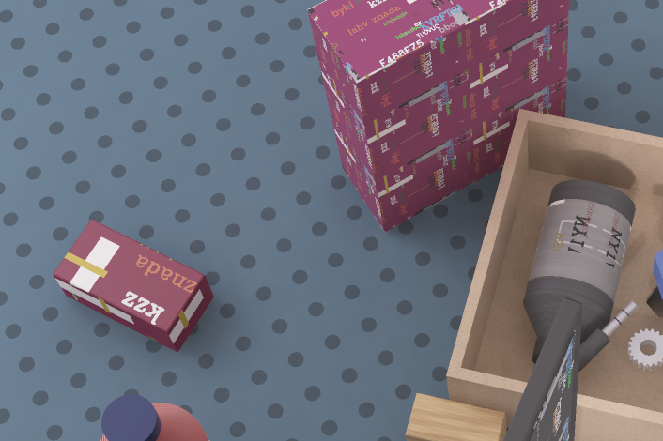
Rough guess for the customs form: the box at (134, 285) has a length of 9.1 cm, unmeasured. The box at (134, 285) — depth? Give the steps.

True size ≈ 10.0 cm
Edges: (68, 251), (199, 318)
Size in pixels = √((199 - 68)² + (318 - 251)²) = 147 px
Focal length ≈ 1690 px
Depth = focal length · true size / size in pixels = 1690 · 10.0 / 147 = 115.0 cm
